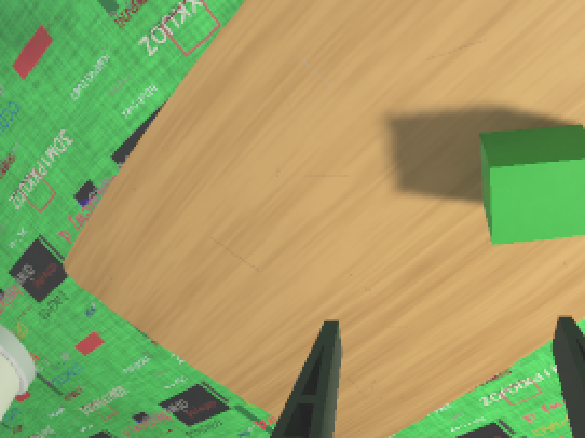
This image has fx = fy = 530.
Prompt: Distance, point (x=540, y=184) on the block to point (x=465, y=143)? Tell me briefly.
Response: Roughly 5.1 cm in a straight line.

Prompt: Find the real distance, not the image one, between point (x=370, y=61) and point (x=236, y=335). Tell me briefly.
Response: Somewhere around 21.5 cm.

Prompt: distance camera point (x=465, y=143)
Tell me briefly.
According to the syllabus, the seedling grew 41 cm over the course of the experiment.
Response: I'd say 26 cm.

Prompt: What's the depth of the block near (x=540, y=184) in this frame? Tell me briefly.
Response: Depth: 22.2 cm.

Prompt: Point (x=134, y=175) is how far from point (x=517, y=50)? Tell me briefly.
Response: Around 22.7 cm, point to point.

